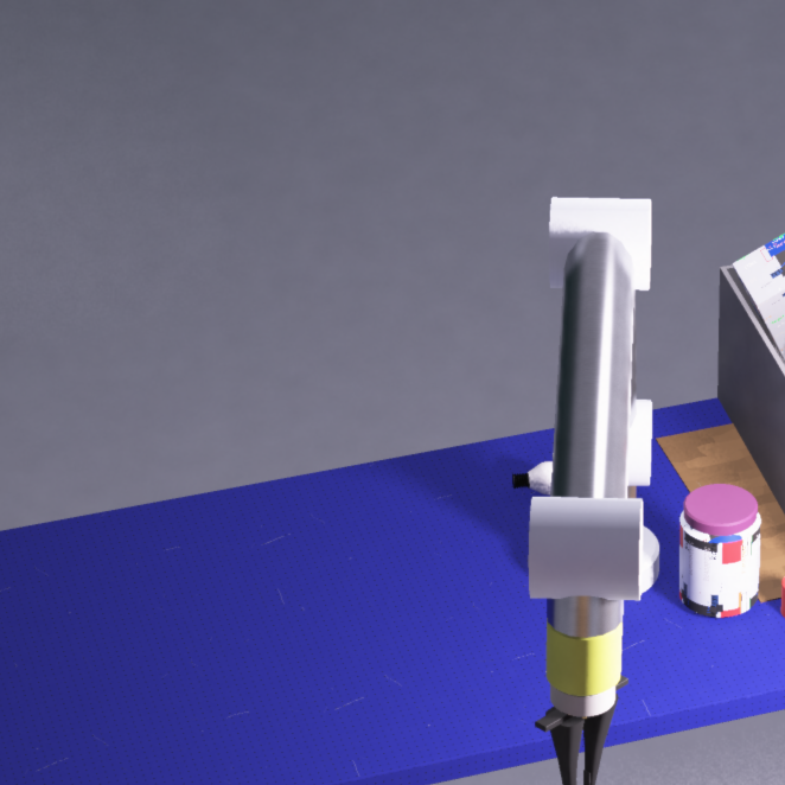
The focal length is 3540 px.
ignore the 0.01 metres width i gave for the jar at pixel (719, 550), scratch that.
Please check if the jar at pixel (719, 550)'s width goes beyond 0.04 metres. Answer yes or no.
yes
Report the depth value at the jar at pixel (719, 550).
3.57 metres
